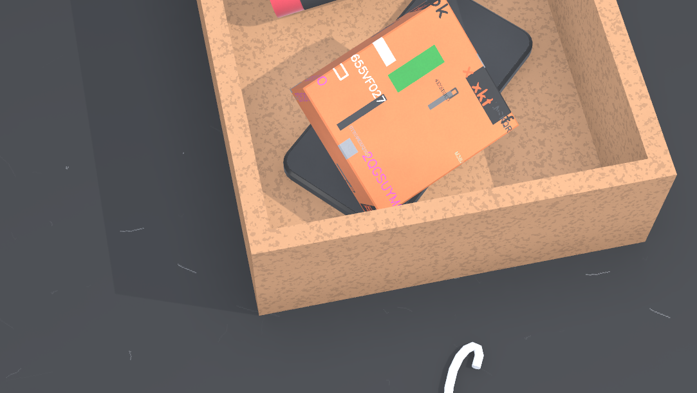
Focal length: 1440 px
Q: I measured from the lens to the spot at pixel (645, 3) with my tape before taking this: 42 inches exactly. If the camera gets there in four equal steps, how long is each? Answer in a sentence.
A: That comes to 10.5 inches.
